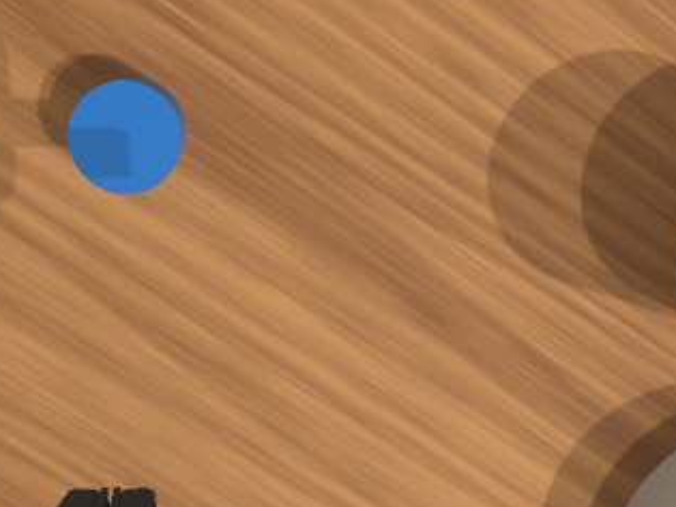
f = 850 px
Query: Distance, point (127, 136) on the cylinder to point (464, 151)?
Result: Around 10.2 centimetres.
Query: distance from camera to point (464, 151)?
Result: Around 26.3 centimetres.
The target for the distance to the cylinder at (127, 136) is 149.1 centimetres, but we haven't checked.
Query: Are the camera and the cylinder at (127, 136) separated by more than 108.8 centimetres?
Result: No.
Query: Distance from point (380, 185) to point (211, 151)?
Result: Around 5.3 centimetres.
